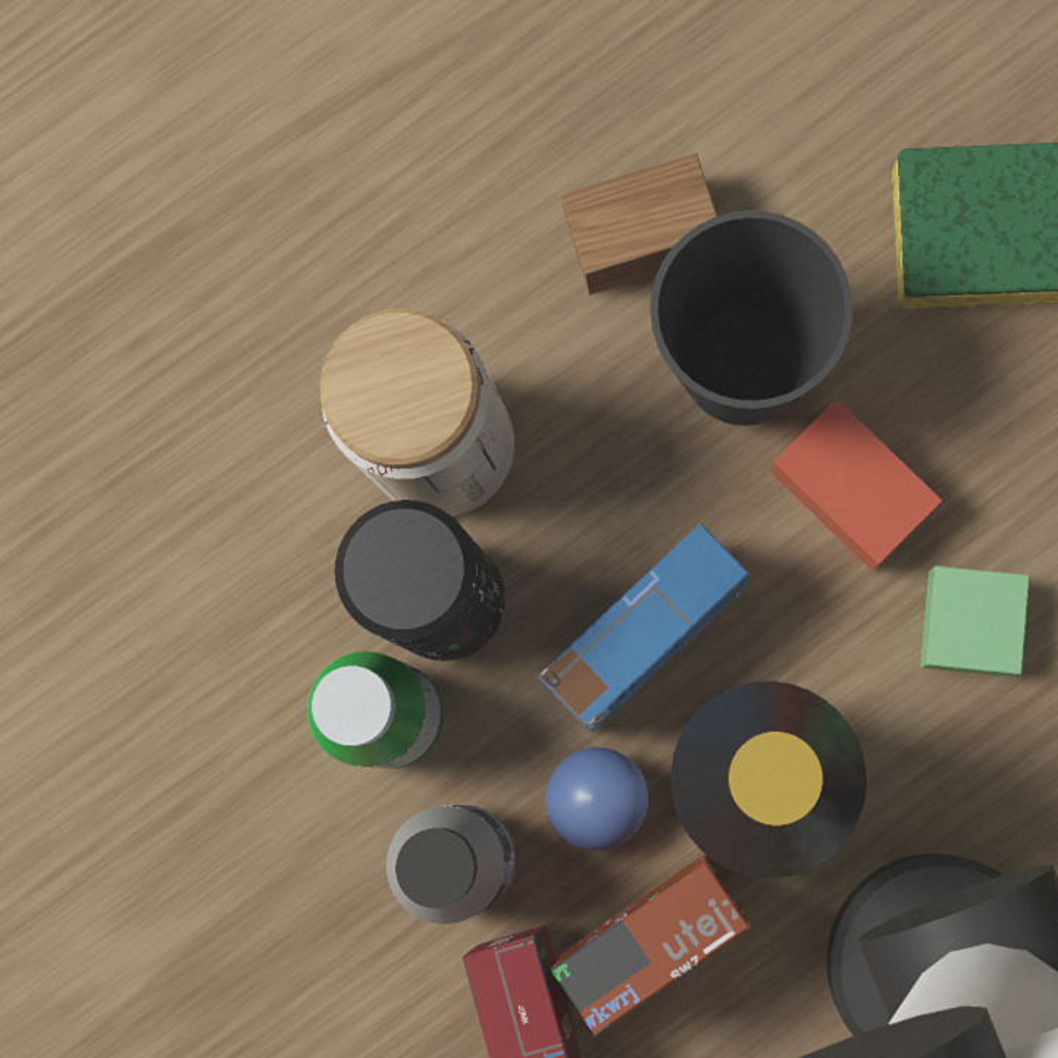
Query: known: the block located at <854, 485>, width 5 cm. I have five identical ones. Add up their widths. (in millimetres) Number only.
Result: 250
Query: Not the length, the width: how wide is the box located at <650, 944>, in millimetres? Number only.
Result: 39
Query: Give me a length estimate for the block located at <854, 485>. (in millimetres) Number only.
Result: 74
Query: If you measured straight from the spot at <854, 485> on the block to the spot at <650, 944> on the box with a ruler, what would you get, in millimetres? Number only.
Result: 260
